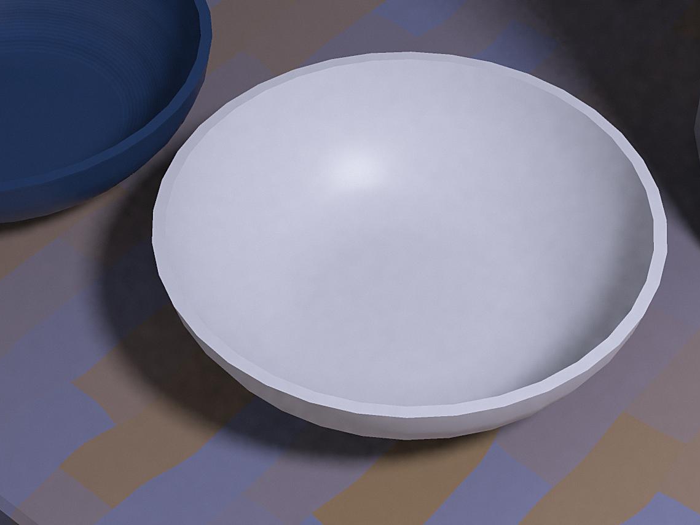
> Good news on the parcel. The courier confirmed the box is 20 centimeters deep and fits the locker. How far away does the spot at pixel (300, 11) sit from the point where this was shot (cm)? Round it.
approx. 50 centimeters
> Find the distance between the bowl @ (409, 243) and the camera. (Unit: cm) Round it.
approx. 42 centimeters
